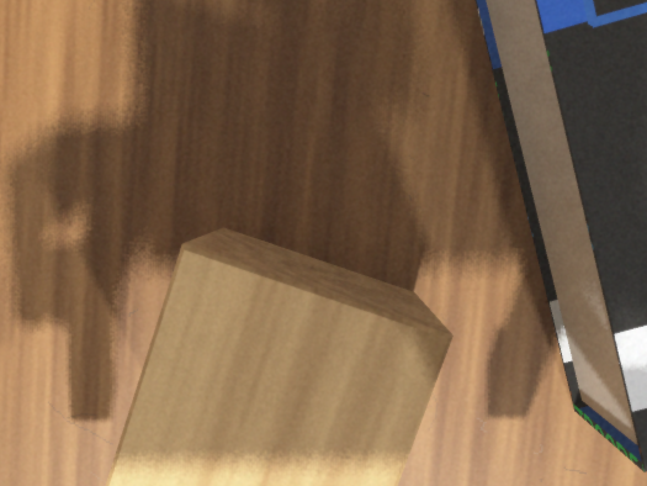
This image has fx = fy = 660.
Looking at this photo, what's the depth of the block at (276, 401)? around 0.108 m
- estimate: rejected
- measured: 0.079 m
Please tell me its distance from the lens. 0.079 m
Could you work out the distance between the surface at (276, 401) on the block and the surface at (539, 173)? around 0.056 m
